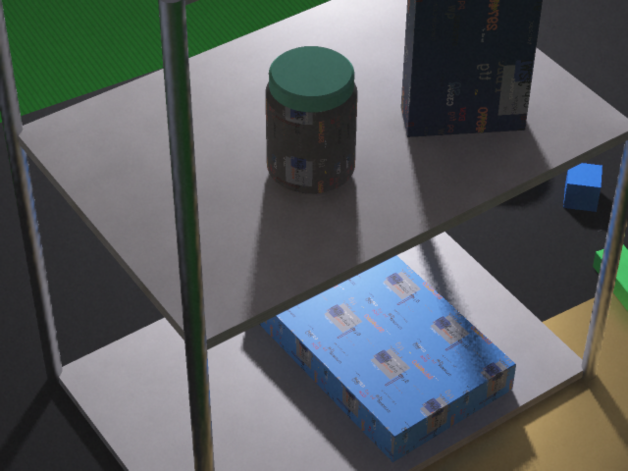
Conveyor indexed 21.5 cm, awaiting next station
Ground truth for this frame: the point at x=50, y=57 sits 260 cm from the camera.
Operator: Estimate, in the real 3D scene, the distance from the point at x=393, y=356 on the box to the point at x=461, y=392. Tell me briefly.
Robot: Straight line: 6.2 cm.
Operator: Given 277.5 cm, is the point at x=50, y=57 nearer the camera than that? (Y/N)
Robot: Y
